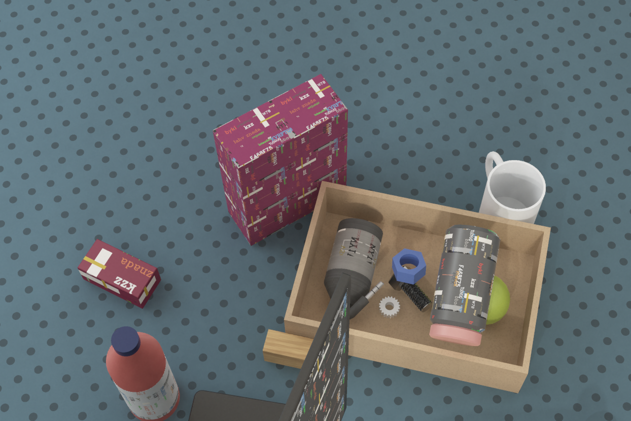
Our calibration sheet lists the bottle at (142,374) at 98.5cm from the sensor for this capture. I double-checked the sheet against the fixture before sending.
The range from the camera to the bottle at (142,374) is 98.5cm.
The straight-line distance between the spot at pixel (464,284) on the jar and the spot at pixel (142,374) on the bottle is 32.6cm.
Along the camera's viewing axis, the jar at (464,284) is 104.8cm out.
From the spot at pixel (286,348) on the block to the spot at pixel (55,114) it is 42.3cm.
